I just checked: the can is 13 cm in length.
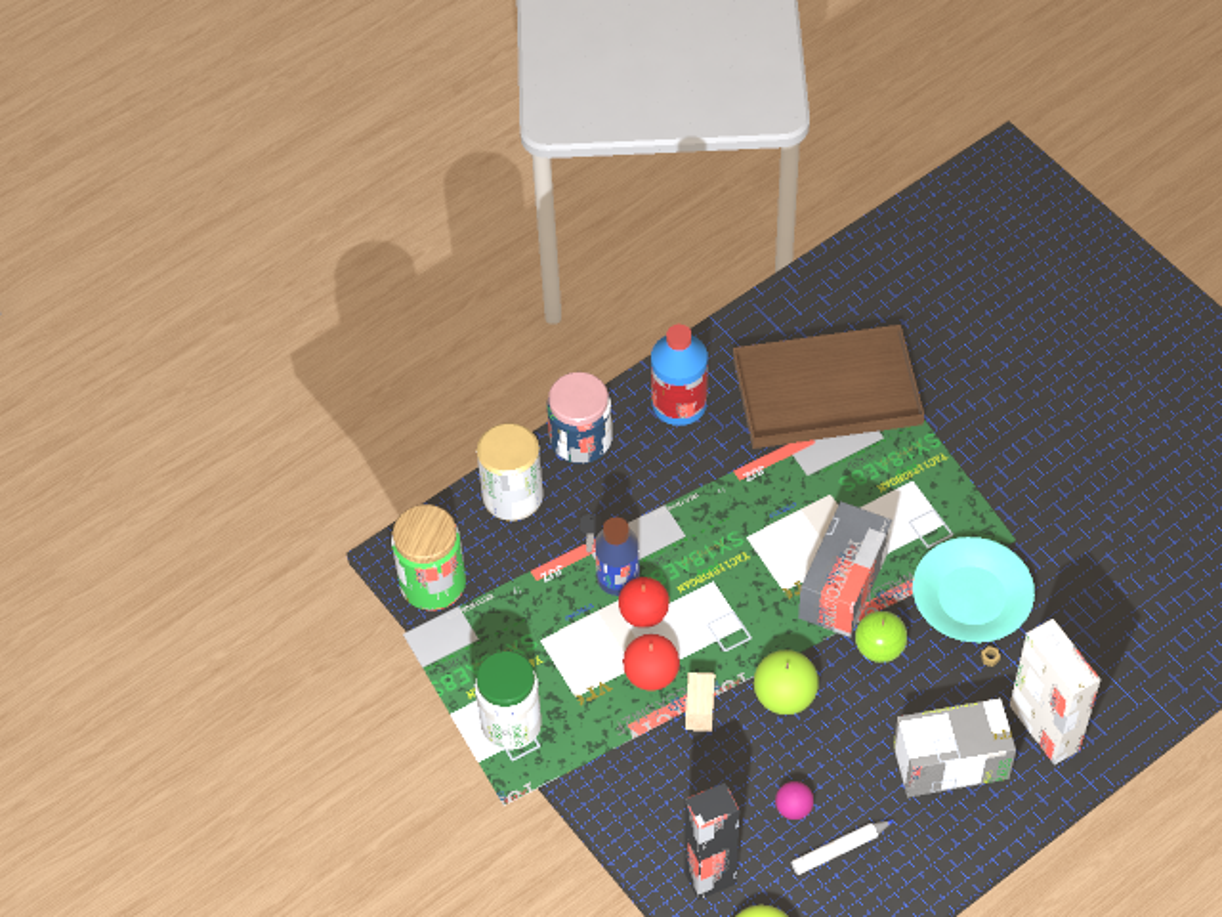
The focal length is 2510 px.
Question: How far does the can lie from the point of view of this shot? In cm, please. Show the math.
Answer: Real span = 13.0 cm (given)
Edges: (505, 424), (514, 519)
Span in pixels = sqrt((514 - 505)^2 + (519 - 424)^2) = 95 px
Distance = focal length * real span / span in pixels = 2510 * 13.0 / 95 = 343.5 cm
